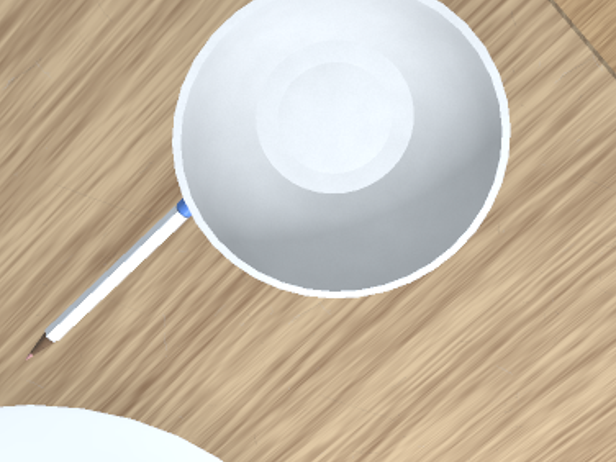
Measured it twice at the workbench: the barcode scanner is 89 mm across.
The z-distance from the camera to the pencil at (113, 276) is 321 mm.
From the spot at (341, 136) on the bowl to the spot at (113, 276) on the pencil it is 115 mm.
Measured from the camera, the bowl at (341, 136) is 301 mm away.
